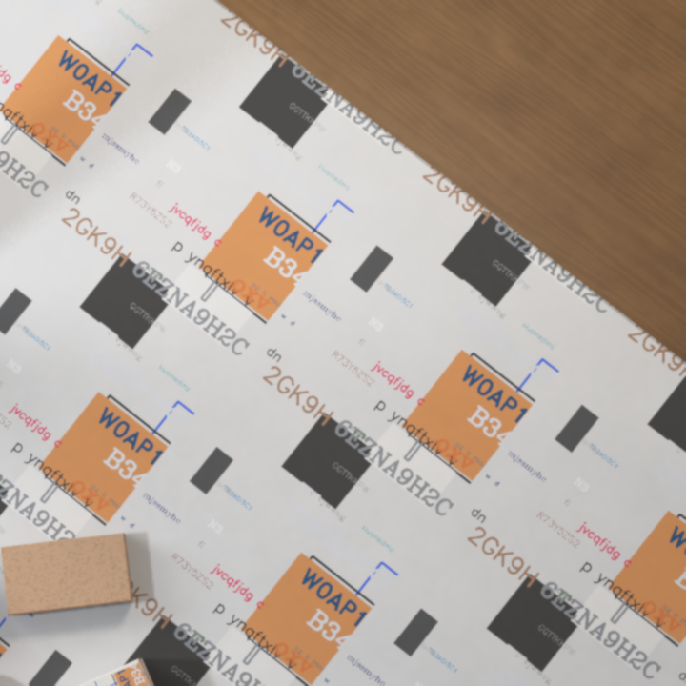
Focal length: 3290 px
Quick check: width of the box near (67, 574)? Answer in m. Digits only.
0.05

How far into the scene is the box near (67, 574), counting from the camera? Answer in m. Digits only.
2.28

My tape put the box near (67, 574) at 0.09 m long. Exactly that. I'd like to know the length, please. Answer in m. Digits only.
0.09

